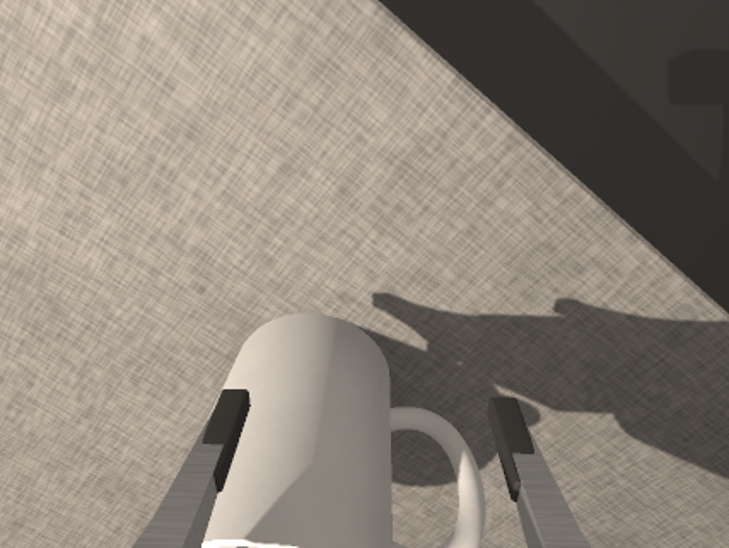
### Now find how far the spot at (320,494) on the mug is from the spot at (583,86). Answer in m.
1.094 m

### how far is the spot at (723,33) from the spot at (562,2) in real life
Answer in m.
0.355 m

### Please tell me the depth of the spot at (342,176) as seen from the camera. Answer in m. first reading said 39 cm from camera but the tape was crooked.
0.195 m

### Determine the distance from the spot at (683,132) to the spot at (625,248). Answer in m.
1.074 m

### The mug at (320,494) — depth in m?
0.148 m

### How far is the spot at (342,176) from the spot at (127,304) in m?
0.13 m

